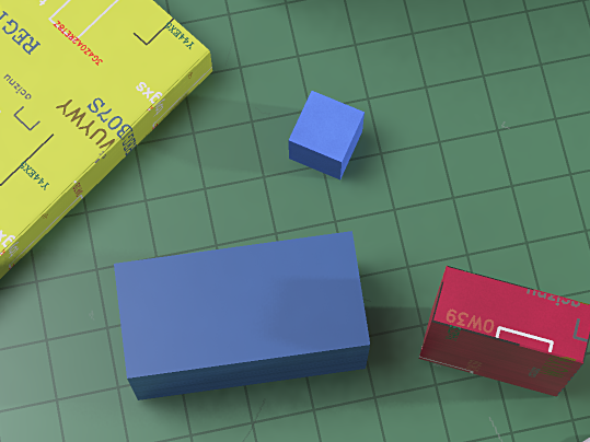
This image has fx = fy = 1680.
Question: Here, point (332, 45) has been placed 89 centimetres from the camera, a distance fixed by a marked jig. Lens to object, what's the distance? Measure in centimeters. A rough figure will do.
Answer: 89 centimetres

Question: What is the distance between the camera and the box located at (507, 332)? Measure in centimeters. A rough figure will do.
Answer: approx. 76 centimetres

